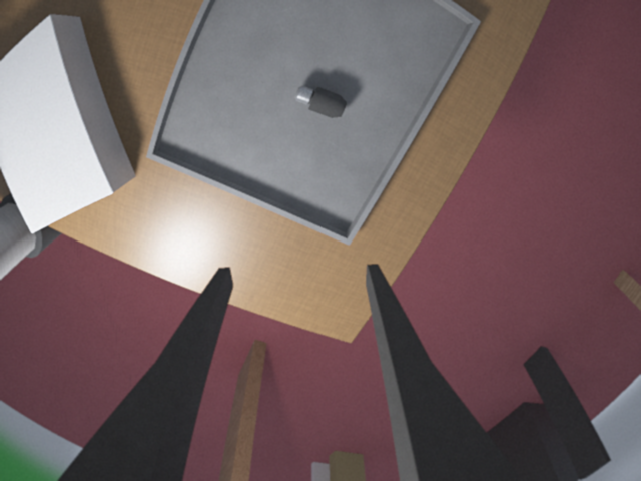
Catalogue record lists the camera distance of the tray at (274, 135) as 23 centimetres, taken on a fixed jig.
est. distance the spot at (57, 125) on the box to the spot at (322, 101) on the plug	19.9 centimetres
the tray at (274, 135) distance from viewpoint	23 centimetres
